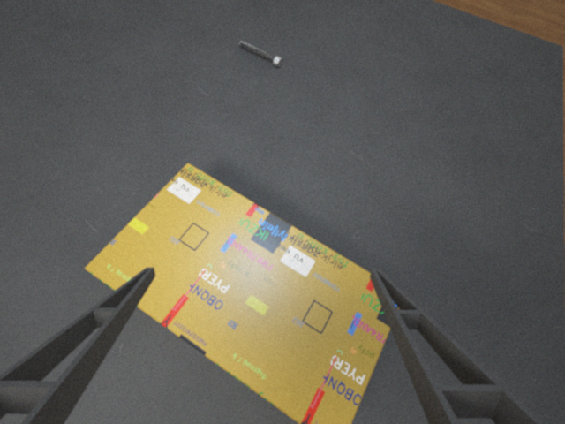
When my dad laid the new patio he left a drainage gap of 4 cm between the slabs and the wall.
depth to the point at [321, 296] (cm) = 20
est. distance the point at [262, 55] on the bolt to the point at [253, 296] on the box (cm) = 28
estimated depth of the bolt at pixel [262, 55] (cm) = 35
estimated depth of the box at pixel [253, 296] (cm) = 20
